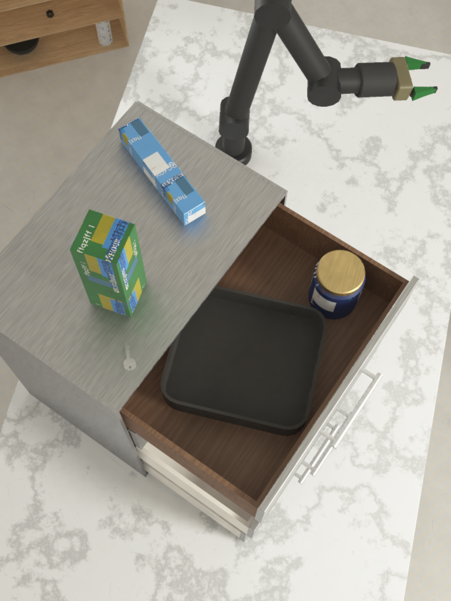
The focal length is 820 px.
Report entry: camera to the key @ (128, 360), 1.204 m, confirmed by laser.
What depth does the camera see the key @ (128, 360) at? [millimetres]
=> 1204
